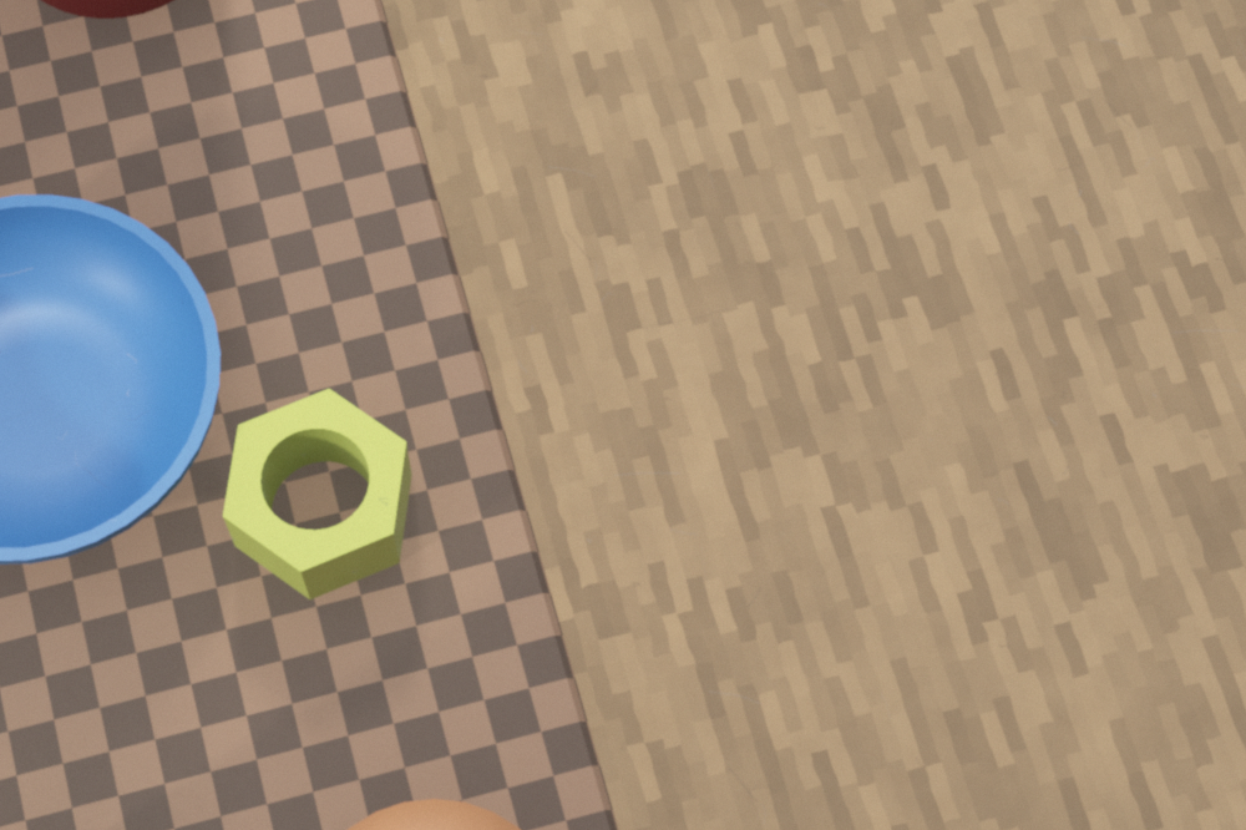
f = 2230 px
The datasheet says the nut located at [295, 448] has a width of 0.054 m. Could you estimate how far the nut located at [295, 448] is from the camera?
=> 0.646 m
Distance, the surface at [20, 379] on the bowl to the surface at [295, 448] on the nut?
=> 0.089 m
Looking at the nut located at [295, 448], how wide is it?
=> 0.054 m
